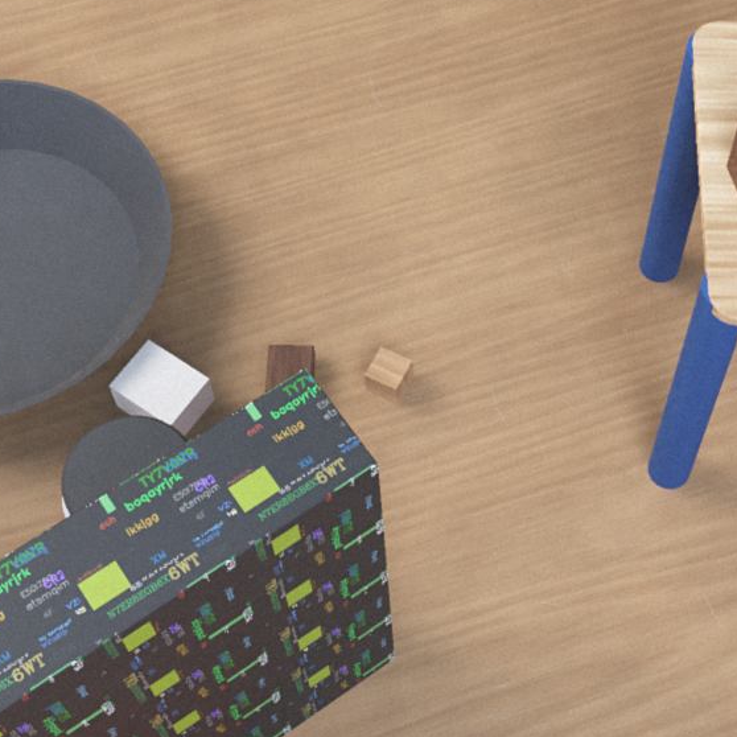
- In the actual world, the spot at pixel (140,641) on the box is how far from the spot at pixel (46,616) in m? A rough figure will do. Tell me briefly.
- It comes to 0.04m.
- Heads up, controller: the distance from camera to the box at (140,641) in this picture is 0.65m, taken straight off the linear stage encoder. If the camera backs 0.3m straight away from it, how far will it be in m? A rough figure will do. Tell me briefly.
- It works out to 0.95m.
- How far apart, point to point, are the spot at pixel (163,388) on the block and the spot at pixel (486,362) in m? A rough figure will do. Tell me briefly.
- 0.19m
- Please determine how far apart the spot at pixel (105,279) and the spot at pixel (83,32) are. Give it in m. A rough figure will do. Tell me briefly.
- I get 0.19m.
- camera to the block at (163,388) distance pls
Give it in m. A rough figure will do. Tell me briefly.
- 0.95m from the camera.
